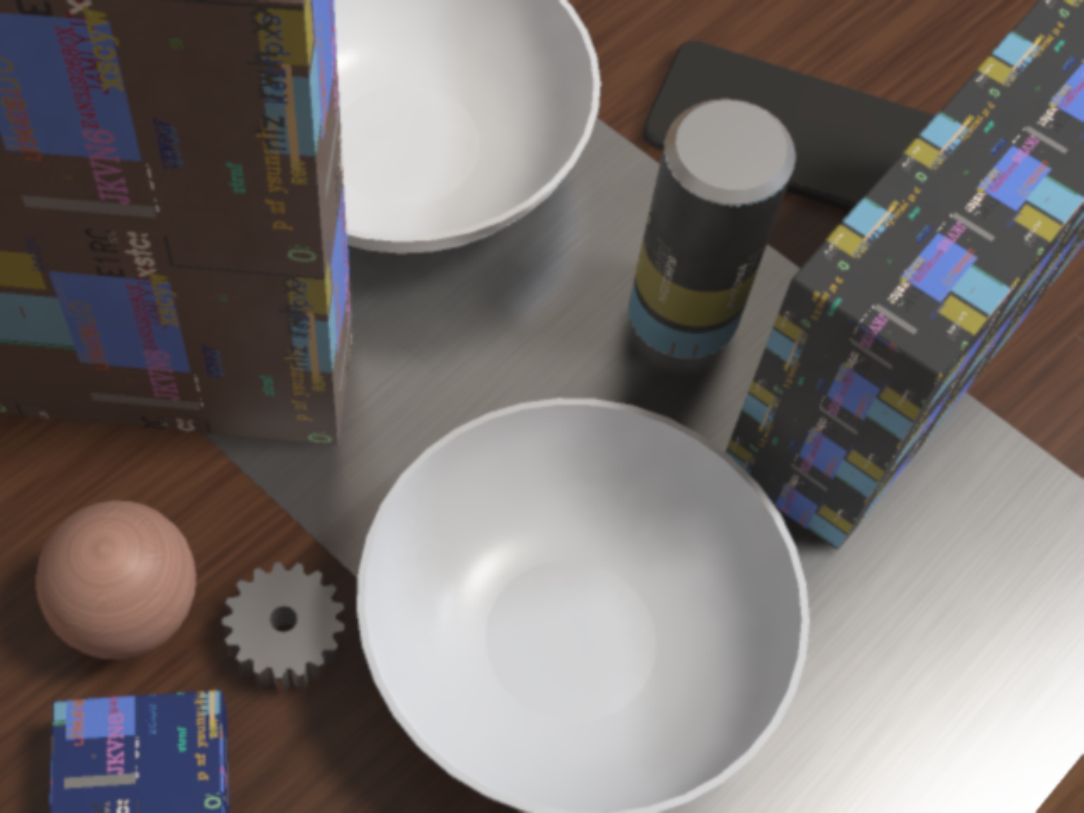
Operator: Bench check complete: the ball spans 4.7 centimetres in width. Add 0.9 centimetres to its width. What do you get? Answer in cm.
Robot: 5.6 centimetres.
